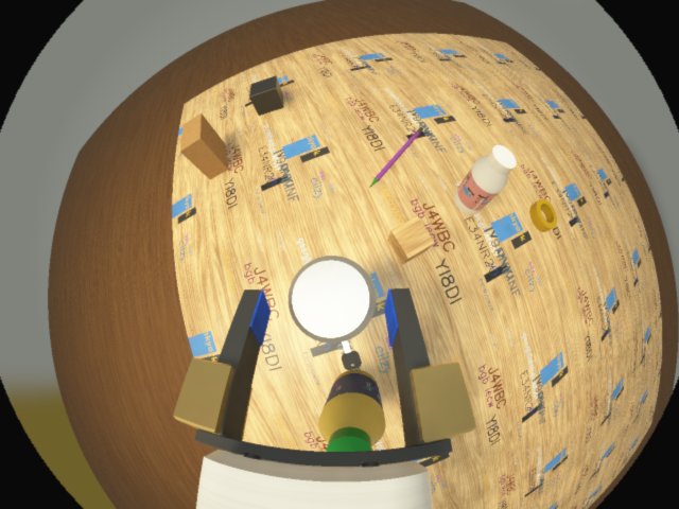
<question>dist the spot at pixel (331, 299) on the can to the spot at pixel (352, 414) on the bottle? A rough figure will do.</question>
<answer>roughly 9 cm</answer>
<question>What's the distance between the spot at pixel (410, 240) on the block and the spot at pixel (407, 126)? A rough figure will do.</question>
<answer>roughly 21 cm</answer>
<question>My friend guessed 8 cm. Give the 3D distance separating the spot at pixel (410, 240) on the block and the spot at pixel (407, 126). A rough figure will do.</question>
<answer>roughly 21 cm</answer>
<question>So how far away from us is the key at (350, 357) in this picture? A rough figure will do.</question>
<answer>roughly 24 cm</answer>
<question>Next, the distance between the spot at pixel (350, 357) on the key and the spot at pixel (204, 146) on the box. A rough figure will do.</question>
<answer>roughly 34 cm</answer>
